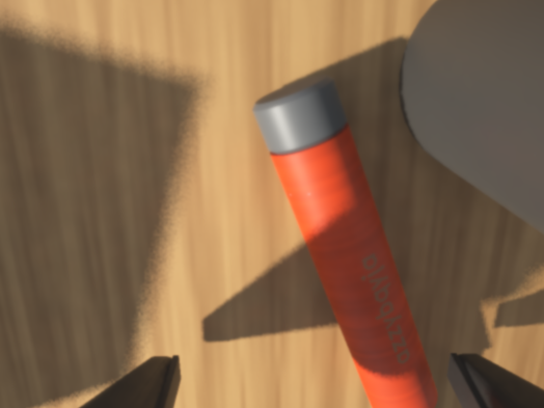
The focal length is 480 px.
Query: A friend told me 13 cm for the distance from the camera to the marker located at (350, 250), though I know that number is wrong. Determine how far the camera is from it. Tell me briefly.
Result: The depth of the marker located at (350, 250) is 10 cm.
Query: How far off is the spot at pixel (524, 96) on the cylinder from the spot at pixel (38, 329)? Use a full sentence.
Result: The vector from the spot at pixel (524, 96) on the cylinder to the spot at pixel (38, 329) has a length of 11.9 cm.
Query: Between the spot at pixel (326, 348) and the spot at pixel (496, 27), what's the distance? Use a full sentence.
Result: A string stretched from the spot at pixel (326, 348) to the spot at pixel (496, 27) would measure 9 cm.
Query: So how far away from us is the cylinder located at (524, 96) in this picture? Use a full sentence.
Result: Along the camera's viewing axis, the cylinder located at (524, 96) is 5.7 cm out.
